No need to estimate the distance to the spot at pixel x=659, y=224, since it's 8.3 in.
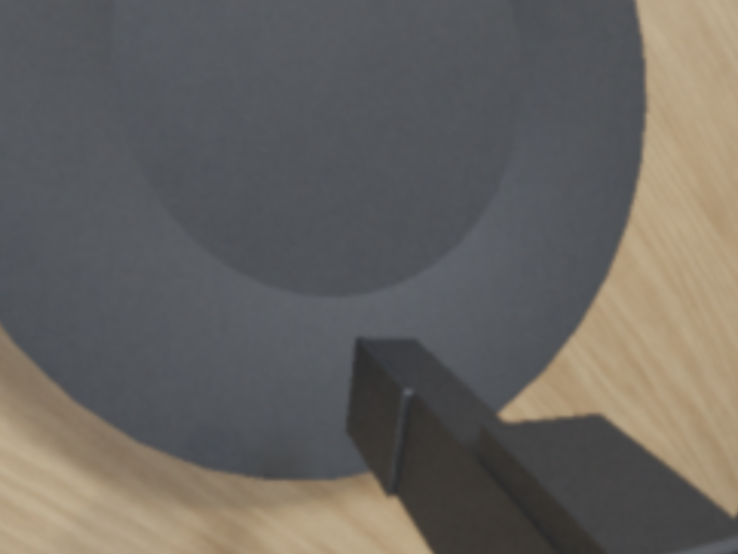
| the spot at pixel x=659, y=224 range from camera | 8.3 in |
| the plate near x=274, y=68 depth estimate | 5.5 in |
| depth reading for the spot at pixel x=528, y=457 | 2.9 in |
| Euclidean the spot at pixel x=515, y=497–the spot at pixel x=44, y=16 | 4.1 in |
